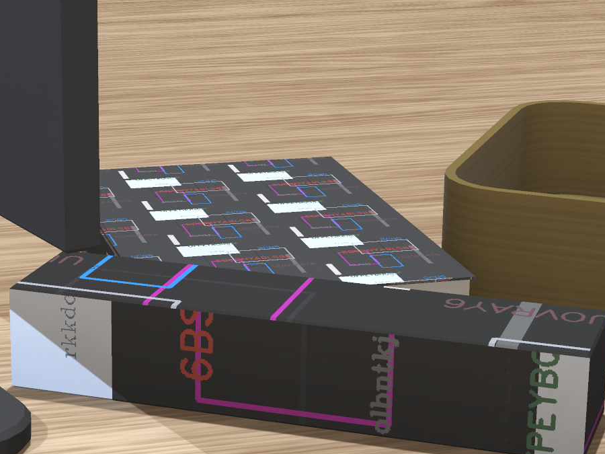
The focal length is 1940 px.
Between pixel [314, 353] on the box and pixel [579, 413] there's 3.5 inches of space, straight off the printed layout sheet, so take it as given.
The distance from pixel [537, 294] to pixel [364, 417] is 5.9 inches.
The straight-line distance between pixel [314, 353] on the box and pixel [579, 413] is 3.5 inches.
